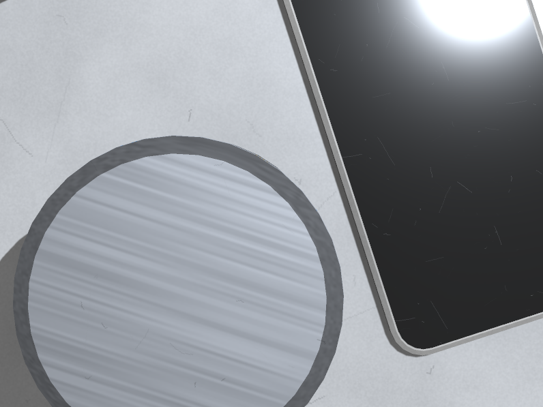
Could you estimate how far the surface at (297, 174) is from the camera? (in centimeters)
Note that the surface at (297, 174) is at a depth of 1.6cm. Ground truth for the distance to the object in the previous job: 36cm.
I think there's been a mix-up: it looks like 42.8cm, not 1.6cm.

